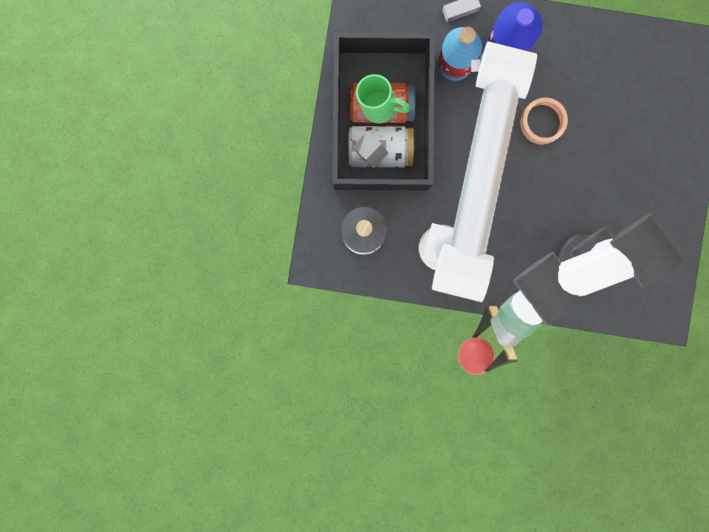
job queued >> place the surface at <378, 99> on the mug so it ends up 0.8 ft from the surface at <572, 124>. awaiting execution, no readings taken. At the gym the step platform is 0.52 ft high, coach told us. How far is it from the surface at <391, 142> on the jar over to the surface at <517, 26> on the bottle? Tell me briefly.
They're about 1.2 ft apart.

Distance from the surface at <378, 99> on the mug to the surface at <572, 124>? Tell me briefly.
My estimate is 1.4 ft.

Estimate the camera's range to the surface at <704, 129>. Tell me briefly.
Its depth is about 8.5 ft.

